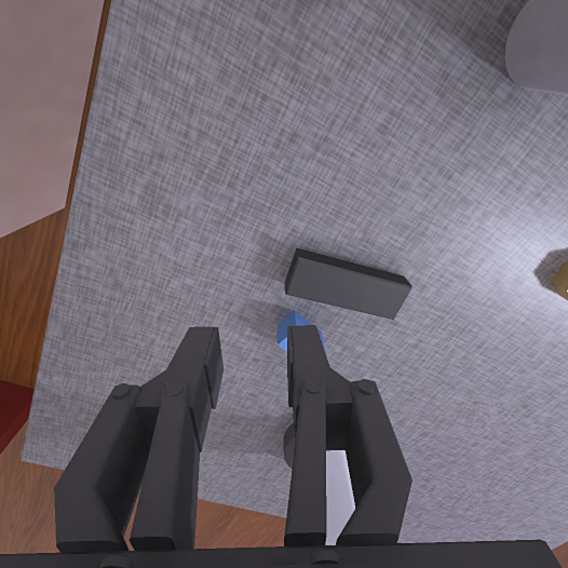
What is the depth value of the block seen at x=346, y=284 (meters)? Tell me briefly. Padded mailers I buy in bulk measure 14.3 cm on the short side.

About 0.23 meters.

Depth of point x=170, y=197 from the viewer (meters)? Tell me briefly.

I'd say 0.212 meters.

